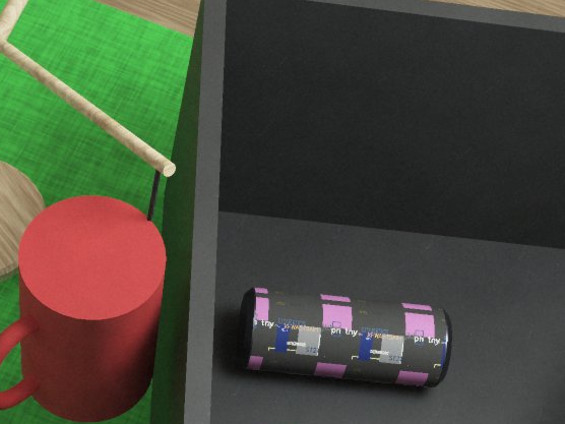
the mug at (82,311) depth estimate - 33 inches.
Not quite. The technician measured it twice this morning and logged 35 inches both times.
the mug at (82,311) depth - 35 inches.
